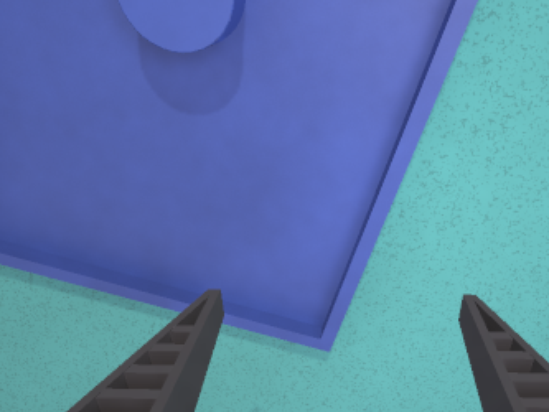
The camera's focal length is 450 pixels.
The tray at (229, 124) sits 21.8 cm from the camera.
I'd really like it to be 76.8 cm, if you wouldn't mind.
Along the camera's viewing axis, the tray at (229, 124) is 21.8 cm out.
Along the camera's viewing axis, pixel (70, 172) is 24.5 cm out.
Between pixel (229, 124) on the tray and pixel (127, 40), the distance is 5.5 cm.
